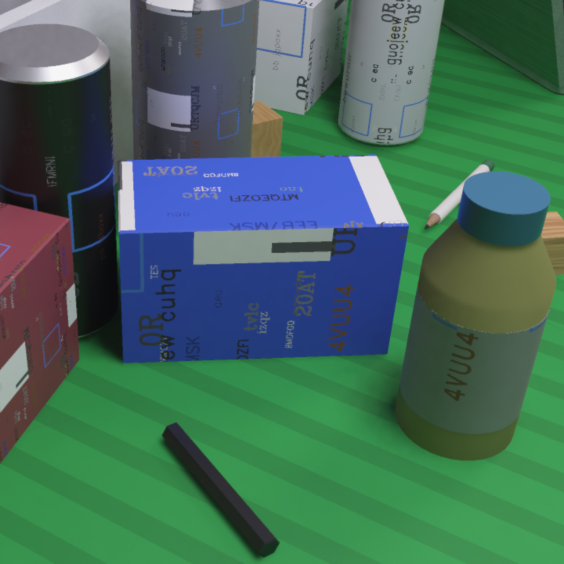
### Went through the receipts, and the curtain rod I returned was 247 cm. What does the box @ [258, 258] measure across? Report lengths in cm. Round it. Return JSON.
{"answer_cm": 12}

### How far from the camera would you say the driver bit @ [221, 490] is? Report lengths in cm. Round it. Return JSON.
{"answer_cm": 37}

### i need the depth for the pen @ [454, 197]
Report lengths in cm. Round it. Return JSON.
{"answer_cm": 55}

